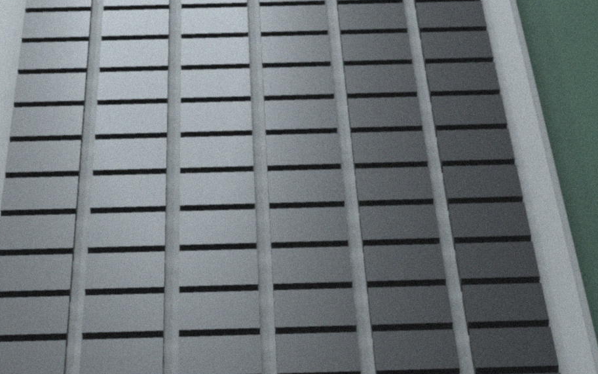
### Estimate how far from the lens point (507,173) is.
708 millimeters.

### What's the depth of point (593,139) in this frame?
764 millimeters.

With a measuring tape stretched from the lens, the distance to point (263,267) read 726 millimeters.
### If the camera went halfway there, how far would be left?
363 millimeters.

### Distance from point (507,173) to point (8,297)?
125 millimeters.

